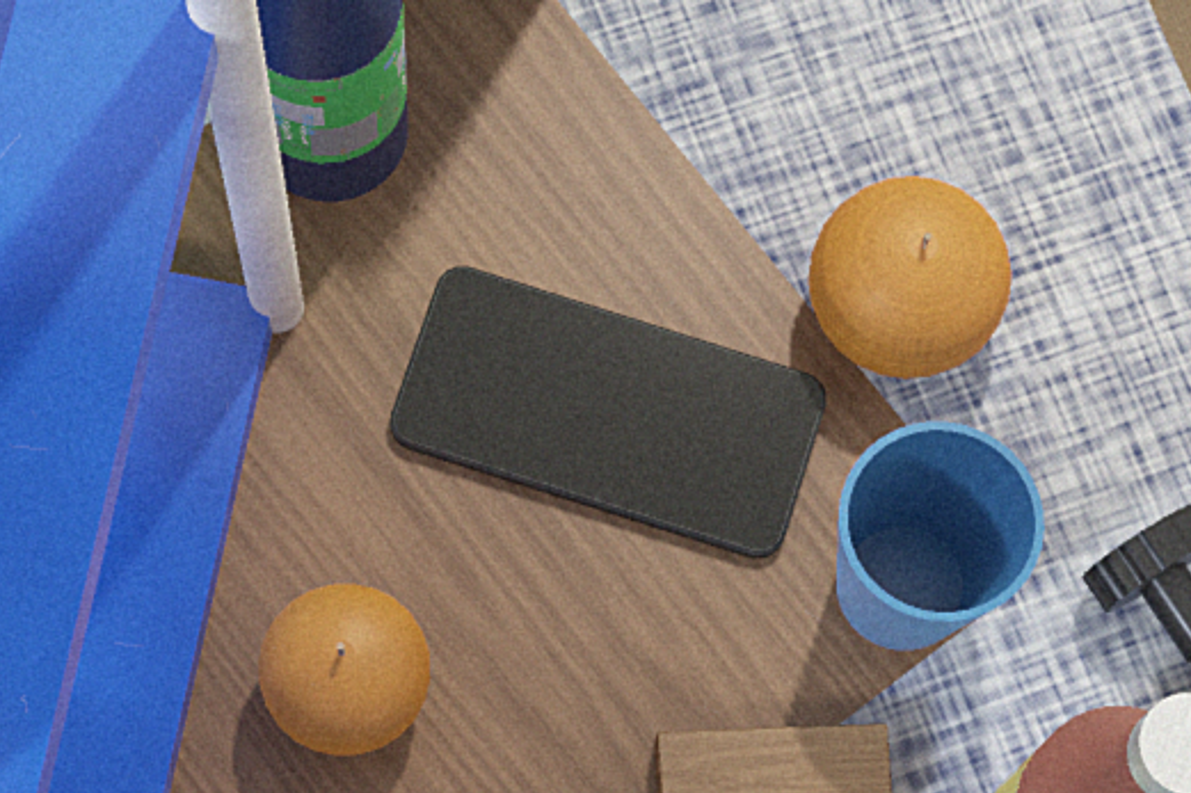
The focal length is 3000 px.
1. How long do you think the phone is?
0.151 meters
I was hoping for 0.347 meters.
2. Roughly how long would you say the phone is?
0.151 meters
